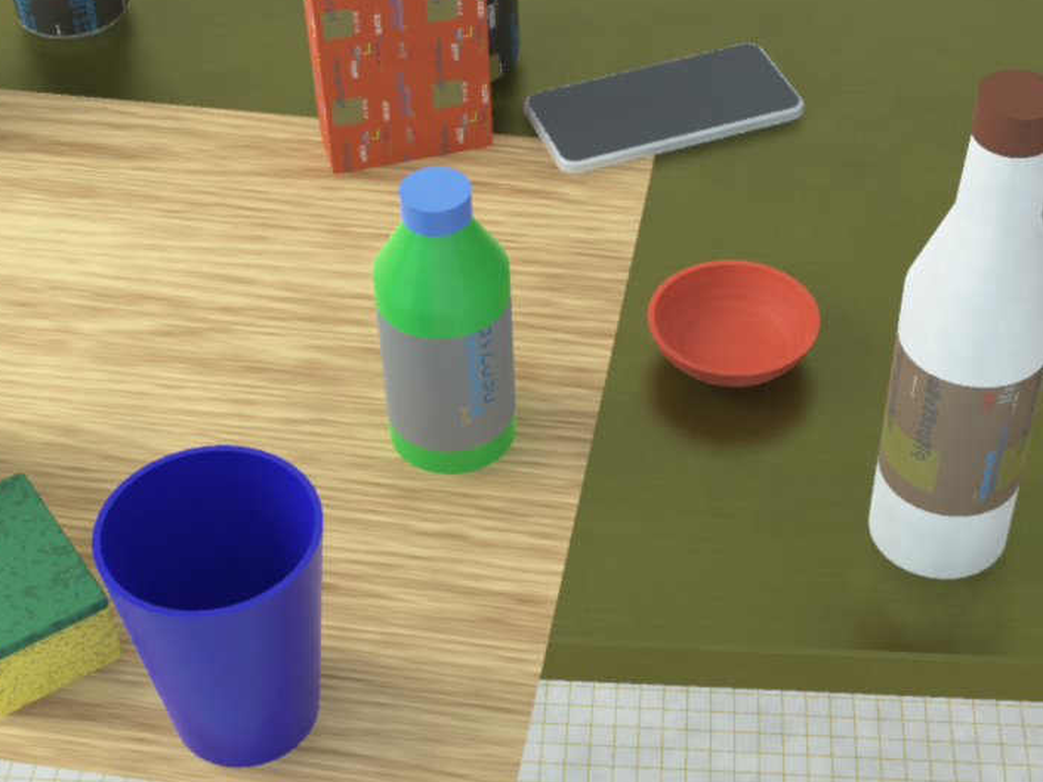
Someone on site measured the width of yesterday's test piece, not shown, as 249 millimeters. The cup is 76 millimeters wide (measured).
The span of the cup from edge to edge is 76 millimeters.
